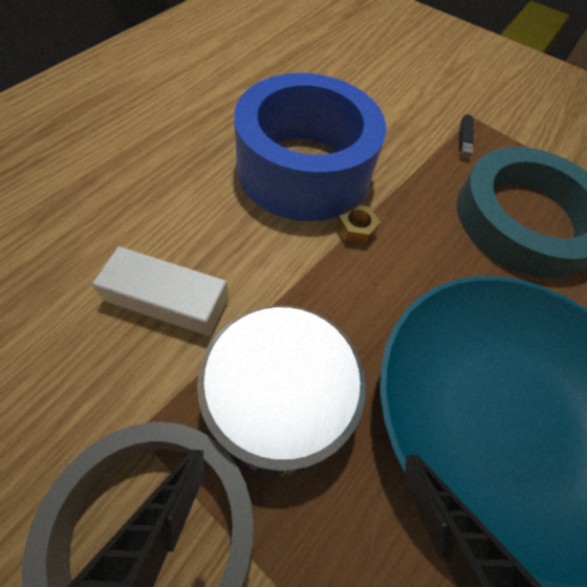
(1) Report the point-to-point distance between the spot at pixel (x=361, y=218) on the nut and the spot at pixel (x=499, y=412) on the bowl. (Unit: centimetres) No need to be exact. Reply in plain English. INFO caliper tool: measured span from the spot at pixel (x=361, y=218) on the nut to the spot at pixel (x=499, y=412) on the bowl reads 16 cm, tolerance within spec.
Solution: Measured point to point, the spot at pixel (x=361, y=218) on the nut and the spot at pixel (x=499, y=412) on the bowl are 16 cm apart.
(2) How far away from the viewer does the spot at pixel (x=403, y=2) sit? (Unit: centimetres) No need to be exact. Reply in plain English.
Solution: The distance from the camera to the spot at pixel (x=403, y=2) is 49 cm.
